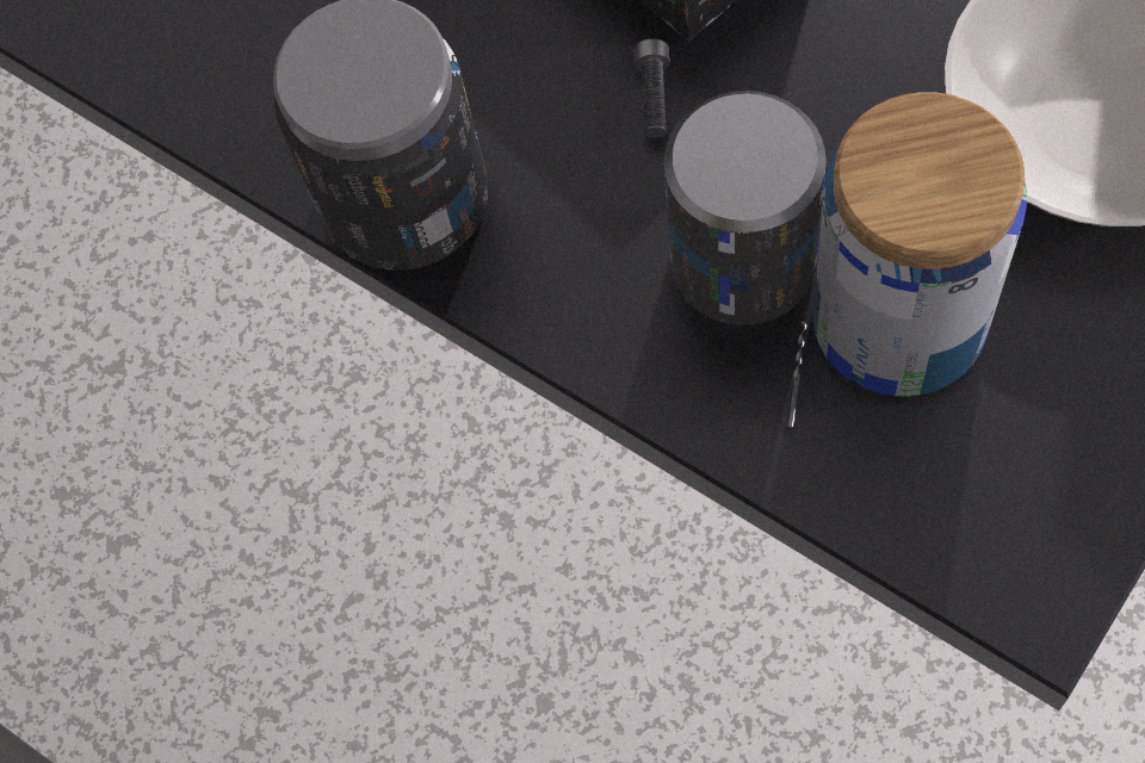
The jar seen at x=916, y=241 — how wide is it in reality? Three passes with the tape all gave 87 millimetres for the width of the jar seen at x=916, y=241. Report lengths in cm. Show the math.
Real size ~ 8.7 cm (given)
No estimate is needed, so the answer is 8.7 cm.
